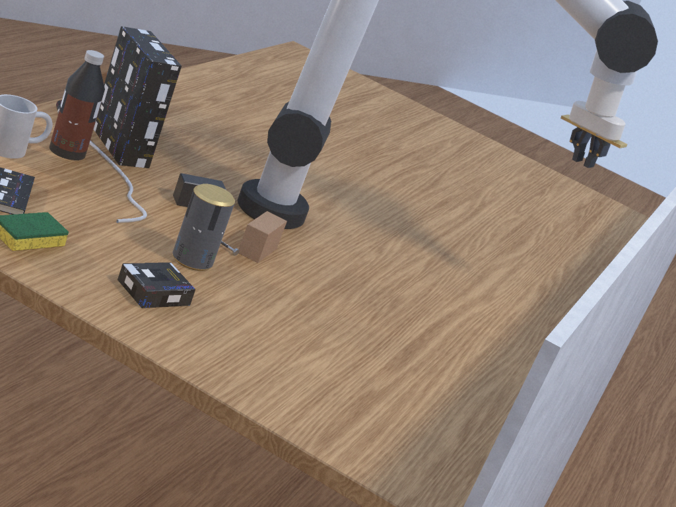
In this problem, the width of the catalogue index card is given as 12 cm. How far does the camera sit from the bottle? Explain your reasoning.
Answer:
Actual size: about 6.2 cm
Opposite edges: (62, 99), (98, 109)
Size in the image = sqrt((98 - 62)^2 + (109 - 99)^2) = 37 px
Focal length: about 1290 px
Depth = focal length * actual size / size in the image = 1290 * 6.2 / 37 = 216.2 cm
